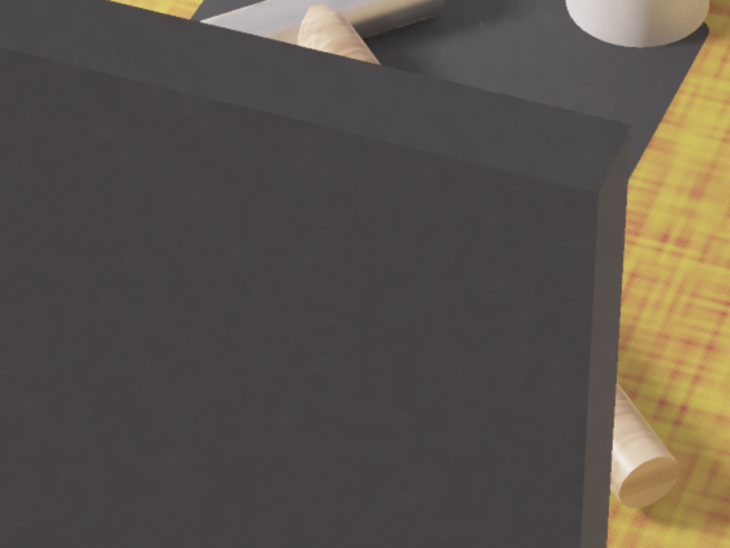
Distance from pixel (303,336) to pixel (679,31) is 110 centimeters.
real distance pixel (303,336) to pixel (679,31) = 110 centimeters
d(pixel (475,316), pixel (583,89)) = 108.5 centimeters
